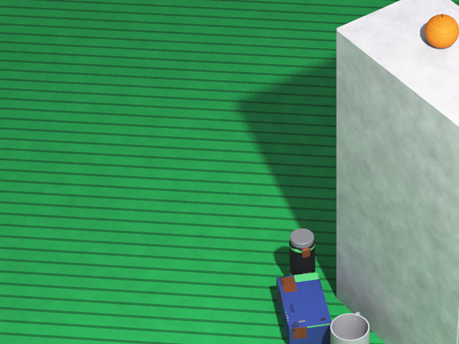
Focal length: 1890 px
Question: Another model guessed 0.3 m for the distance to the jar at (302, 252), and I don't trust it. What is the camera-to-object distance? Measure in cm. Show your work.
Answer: Actual span ~ 10.7 cm
Endpoints: (301, 228), (302, 274)
Apparent span = sqrt((302 - 301)**2 + (274 - 228)**2) = 46 px
Depth = focal length * actual span / apparent span = 1890 * 10.7 / 46 = 439.6 cm
